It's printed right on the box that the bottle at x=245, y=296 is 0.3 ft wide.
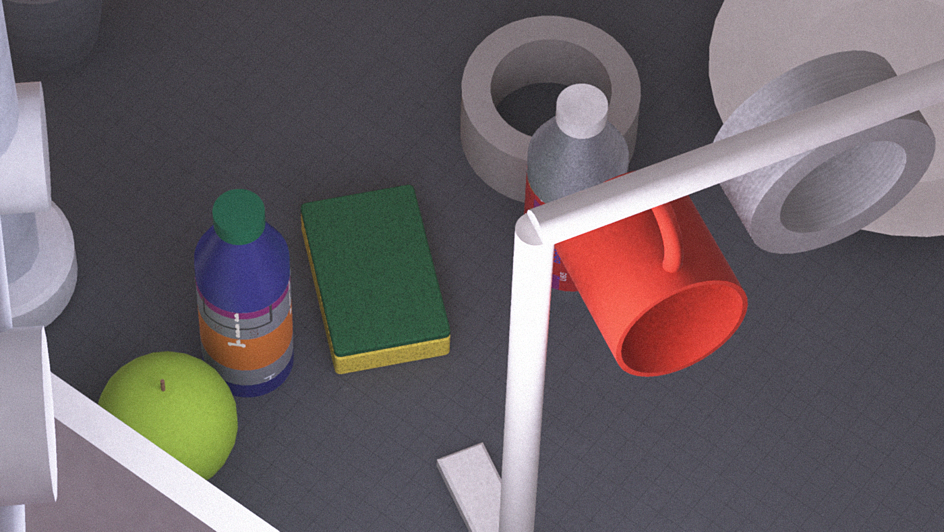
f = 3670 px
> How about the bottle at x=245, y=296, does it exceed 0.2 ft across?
Yes.
